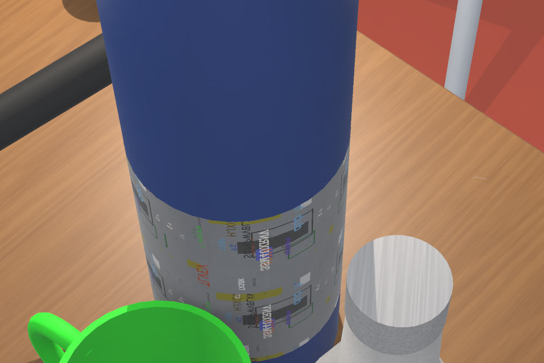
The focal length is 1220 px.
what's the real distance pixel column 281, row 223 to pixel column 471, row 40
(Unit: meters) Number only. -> 1.05
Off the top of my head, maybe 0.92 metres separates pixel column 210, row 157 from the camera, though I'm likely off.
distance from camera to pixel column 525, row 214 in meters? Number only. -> 0.63
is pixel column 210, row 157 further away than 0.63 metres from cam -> no
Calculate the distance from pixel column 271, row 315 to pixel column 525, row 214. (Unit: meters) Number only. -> 0.18
